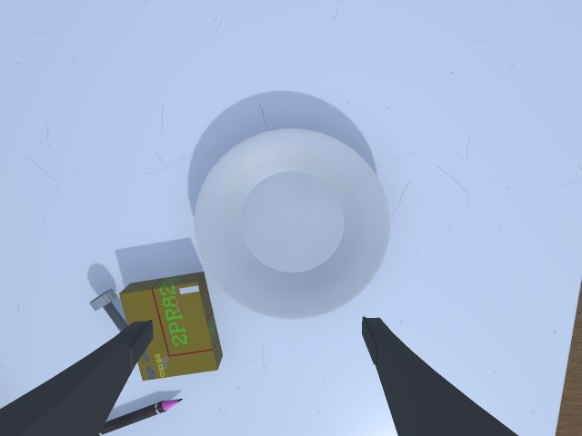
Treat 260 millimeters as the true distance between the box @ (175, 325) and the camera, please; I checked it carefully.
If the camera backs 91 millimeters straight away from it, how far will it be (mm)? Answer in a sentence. Going by the figure you gave, it's 351 millimeters.
